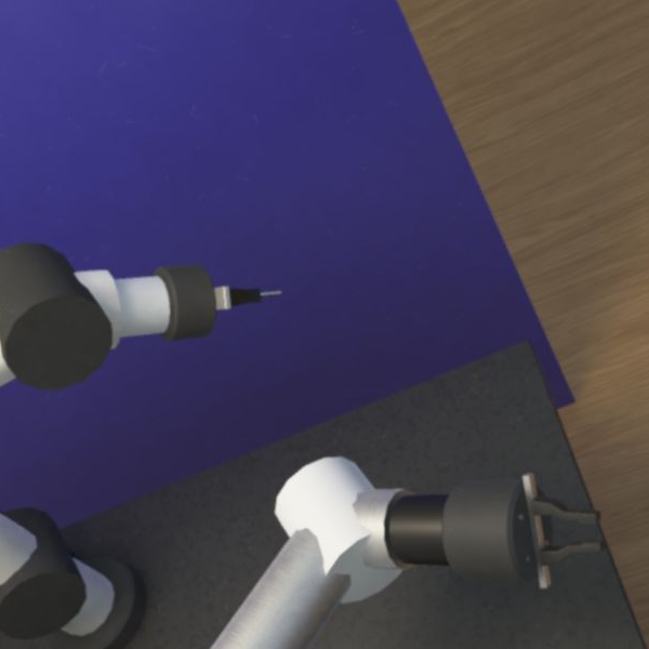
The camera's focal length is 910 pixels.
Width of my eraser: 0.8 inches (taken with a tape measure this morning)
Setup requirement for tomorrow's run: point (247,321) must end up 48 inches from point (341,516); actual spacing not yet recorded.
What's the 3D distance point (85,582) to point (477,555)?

23.7 inches

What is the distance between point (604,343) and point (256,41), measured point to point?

41 inches

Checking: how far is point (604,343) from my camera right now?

73.3 inches

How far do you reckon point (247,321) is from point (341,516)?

29 inches

